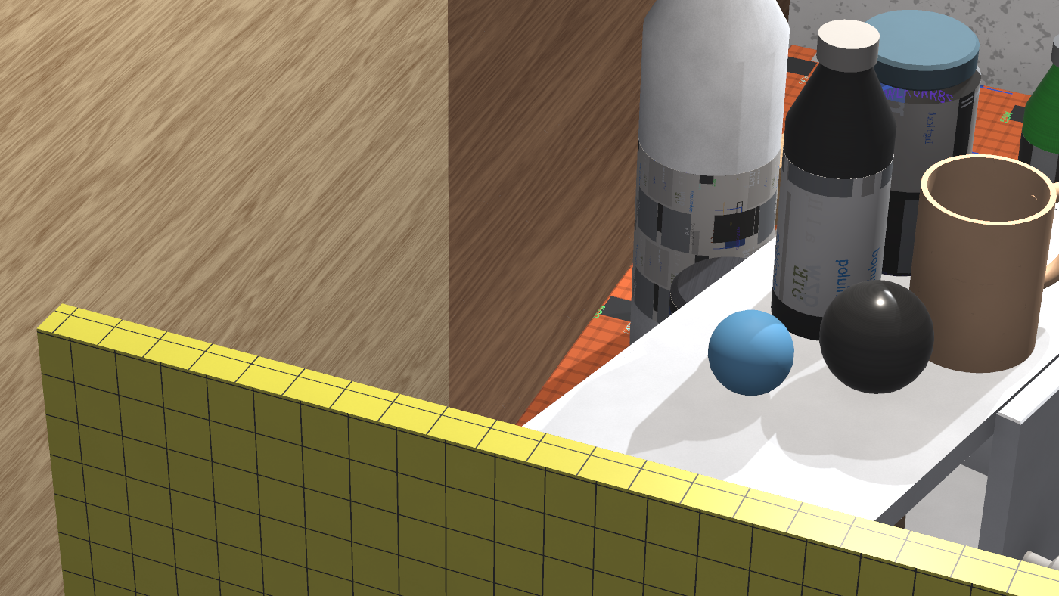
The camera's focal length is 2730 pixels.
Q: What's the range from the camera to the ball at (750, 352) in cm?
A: 134
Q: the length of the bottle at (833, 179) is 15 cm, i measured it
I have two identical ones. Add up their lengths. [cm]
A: 30
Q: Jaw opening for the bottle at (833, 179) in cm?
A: 5
